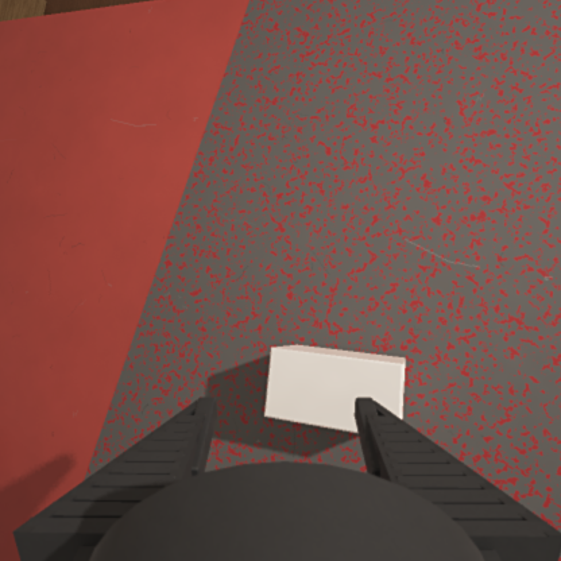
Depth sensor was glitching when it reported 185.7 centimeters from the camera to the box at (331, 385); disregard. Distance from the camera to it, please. approximately 20.6 centimeters
